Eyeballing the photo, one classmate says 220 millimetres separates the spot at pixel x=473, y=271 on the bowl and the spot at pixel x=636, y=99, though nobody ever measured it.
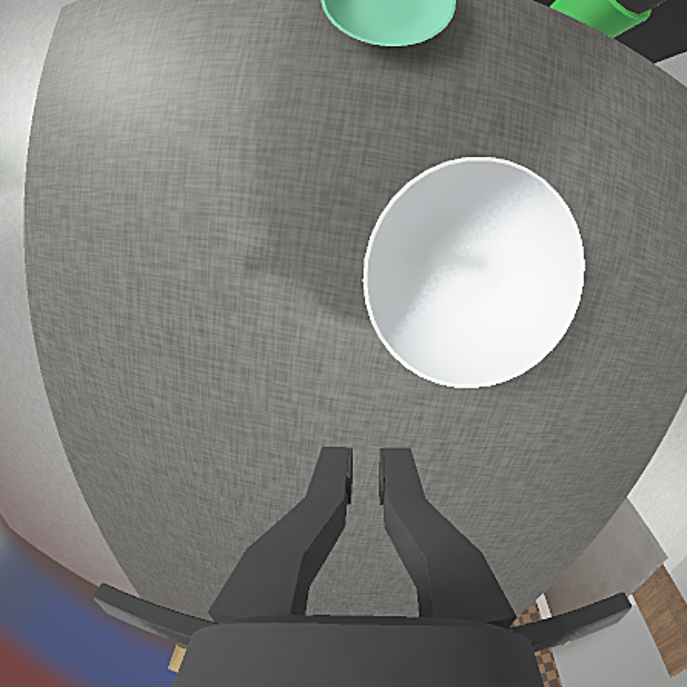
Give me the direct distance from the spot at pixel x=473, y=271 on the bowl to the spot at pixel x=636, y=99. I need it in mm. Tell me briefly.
295 mm
